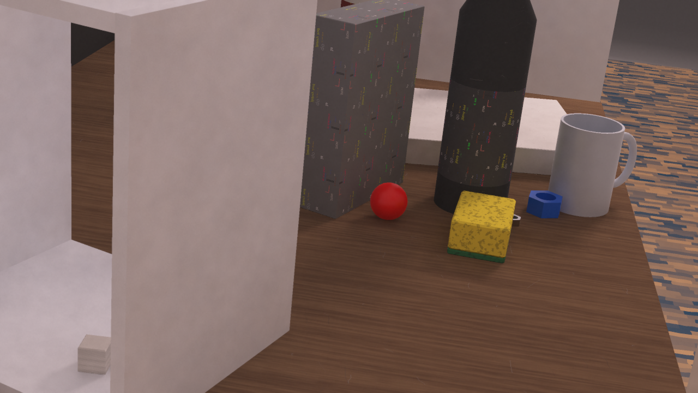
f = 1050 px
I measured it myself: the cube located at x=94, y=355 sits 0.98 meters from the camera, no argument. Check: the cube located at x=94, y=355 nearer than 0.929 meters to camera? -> Nope.
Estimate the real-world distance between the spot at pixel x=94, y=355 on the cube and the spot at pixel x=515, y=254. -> 0.609 meters
